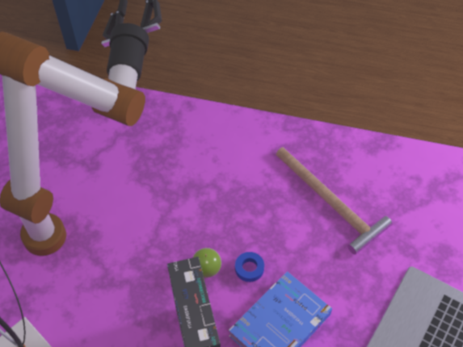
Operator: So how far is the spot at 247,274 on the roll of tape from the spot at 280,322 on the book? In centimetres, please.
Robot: 12.7 centimeters
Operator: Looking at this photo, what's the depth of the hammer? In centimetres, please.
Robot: 148 centimeters
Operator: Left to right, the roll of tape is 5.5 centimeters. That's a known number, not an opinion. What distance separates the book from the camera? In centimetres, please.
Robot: 124 centimeters
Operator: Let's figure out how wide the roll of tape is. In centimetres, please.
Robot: 5.5 centimeters
